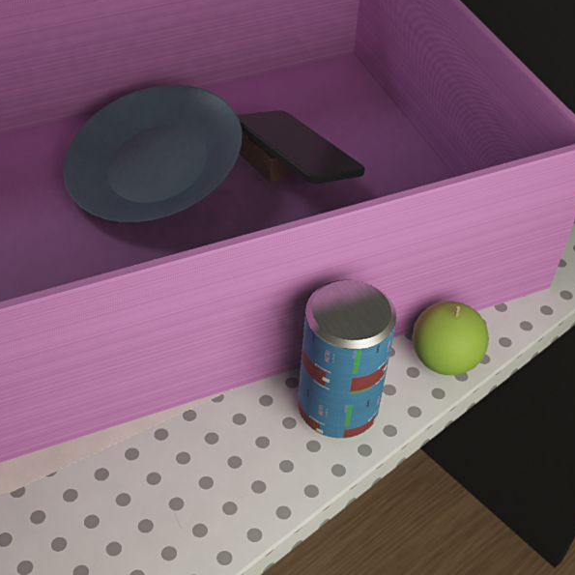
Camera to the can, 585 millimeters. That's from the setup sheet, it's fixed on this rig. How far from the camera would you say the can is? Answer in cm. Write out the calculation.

Distance from the camera ≈ 58.5 cm (from the question)
No estimate is needed, so the answer is 58.5 cm.
